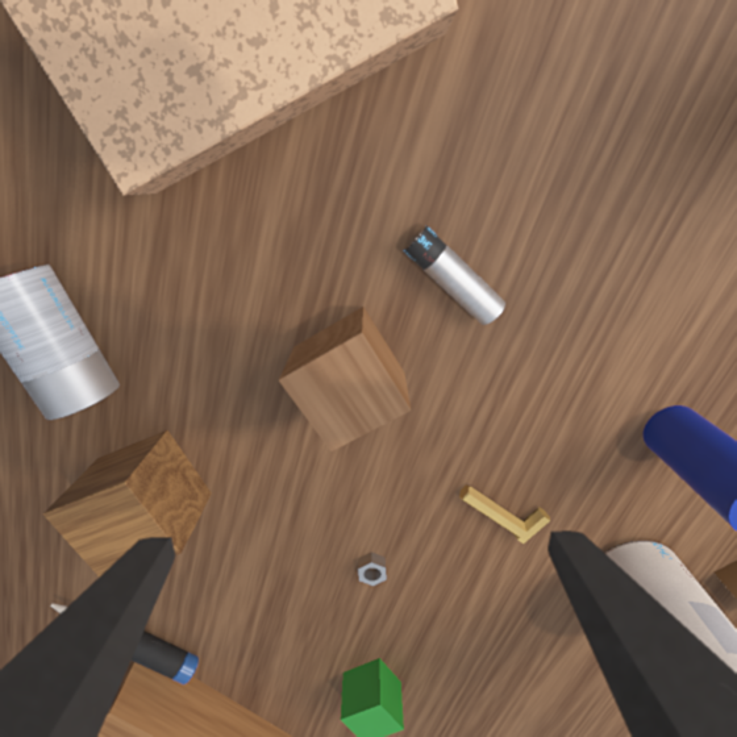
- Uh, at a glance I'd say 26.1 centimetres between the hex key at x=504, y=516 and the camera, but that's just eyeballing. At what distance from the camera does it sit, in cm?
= 24.8
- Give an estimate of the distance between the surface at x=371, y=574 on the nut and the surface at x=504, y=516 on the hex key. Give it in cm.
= 8.8
